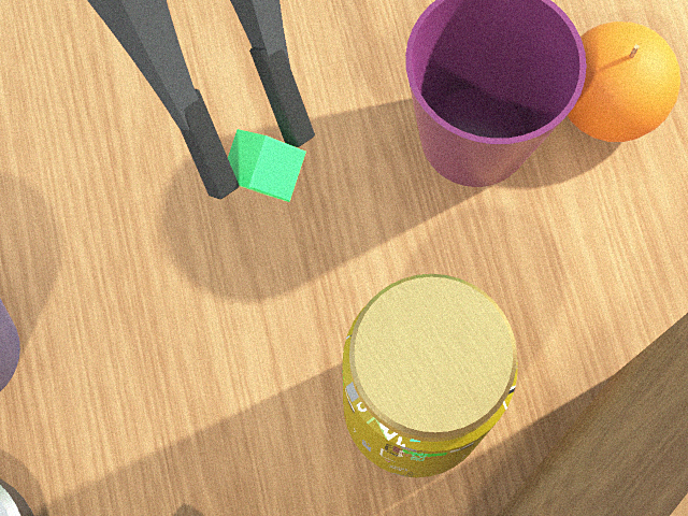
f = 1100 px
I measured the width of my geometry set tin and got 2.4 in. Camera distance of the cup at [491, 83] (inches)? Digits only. 24.1
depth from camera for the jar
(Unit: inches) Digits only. 17.5
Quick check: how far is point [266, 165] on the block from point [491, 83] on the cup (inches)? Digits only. 10.2
